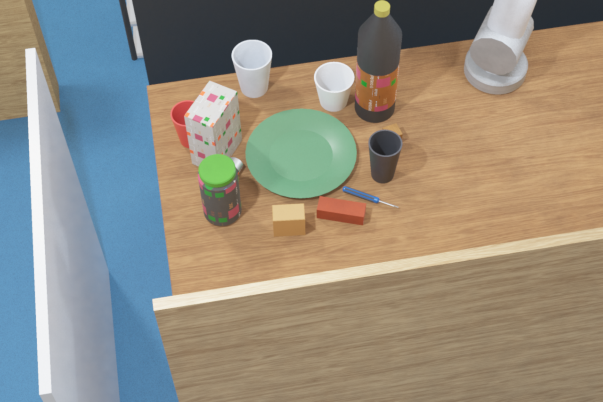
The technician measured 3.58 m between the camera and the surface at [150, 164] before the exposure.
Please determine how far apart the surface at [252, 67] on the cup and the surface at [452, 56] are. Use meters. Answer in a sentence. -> It comes to 0.51 m.
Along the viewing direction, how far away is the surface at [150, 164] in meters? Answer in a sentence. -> It's 3.58 m, as stated.
